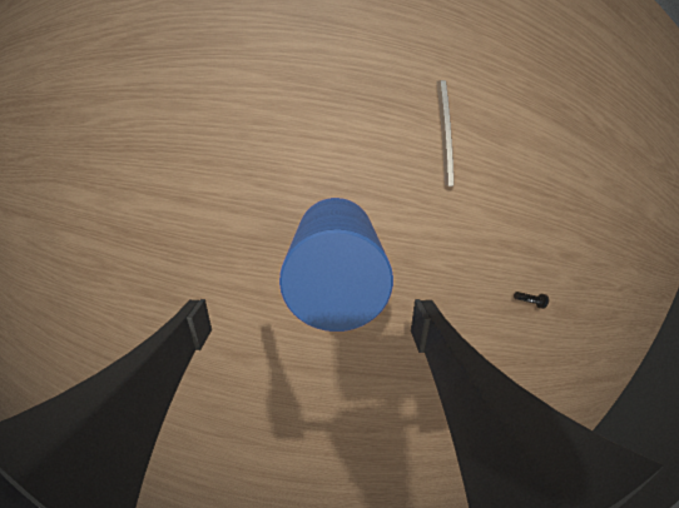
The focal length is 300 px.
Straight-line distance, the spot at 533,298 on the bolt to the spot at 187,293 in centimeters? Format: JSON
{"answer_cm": 24.5}

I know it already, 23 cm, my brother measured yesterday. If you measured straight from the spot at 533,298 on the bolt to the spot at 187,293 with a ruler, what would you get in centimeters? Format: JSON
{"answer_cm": 23}

